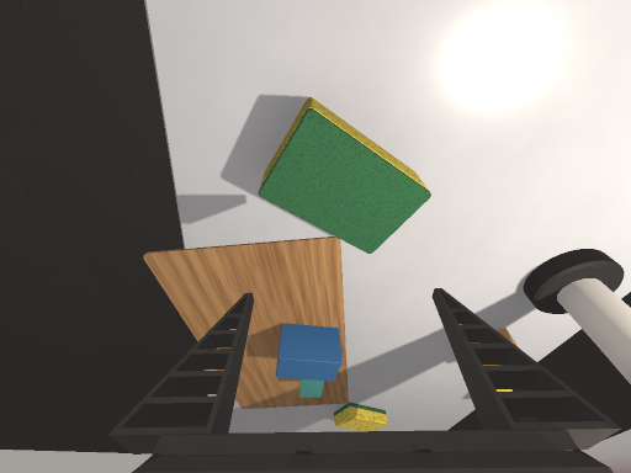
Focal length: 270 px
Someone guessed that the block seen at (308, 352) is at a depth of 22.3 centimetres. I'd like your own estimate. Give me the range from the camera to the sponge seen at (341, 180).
20 centimetres
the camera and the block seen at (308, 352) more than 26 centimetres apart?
Yes
